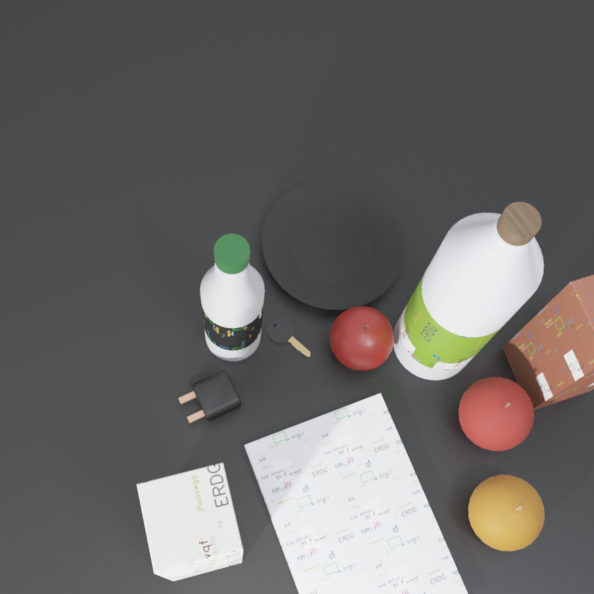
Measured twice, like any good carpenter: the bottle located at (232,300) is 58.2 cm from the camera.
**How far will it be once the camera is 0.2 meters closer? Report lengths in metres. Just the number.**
0.382

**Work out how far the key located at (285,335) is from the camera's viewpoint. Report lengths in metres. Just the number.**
0.707

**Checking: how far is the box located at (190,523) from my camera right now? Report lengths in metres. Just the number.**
0.498

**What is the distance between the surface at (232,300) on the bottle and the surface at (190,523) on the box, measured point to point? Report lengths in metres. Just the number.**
0.157

